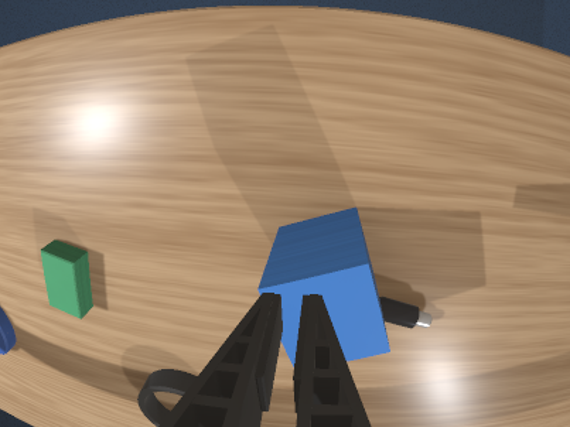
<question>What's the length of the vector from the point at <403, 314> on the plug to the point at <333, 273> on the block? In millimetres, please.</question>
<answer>108</answer>
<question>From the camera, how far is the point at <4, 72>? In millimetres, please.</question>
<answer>221</answer>
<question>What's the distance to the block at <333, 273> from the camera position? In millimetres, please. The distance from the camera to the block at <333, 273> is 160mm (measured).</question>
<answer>160</answer>
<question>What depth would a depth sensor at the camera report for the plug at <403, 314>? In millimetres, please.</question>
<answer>236</answer>
